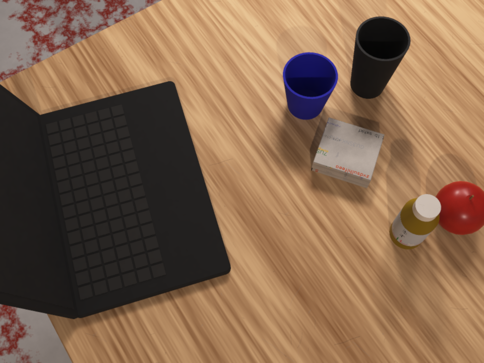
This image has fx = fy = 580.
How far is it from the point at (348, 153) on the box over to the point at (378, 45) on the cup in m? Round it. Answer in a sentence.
Between the point at (348, 153) on the box and the point at (378, 45) on the cup, the distance is 0.16 metres.
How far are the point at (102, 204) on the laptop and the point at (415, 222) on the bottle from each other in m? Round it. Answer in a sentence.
Measured point to point, the point at (102, 204) on the laptop and the point at (415, 222) on the bottle are 0.41 metres apart.
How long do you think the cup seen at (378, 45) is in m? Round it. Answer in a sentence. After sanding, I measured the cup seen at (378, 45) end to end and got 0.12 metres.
The longest visible dimension of the cup seen at (378, 45) is 0.12 metres.
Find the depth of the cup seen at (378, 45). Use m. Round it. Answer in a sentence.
In camera coordinates, the cup seen at (378, 45) has a depth of 0.84 metres.
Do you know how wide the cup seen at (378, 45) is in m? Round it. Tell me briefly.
The cup seen at (378, 45) measures 0.07 metres across.
